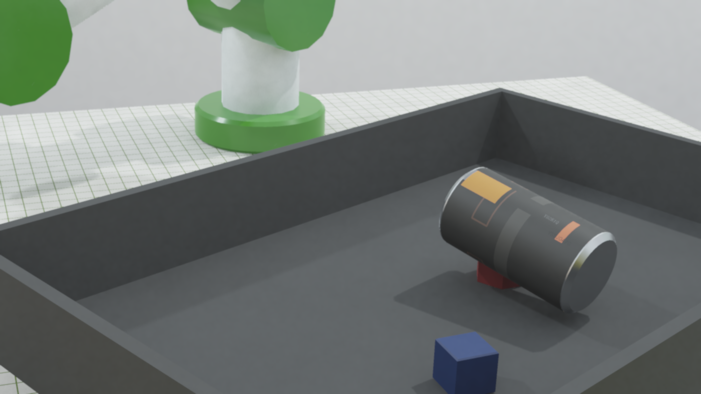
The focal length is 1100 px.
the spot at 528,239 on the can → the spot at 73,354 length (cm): 32.8
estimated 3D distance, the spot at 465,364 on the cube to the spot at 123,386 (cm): 21.5
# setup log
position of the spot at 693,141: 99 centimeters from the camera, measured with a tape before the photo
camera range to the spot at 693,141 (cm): 99
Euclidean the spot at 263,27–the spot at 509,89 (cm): 43.4
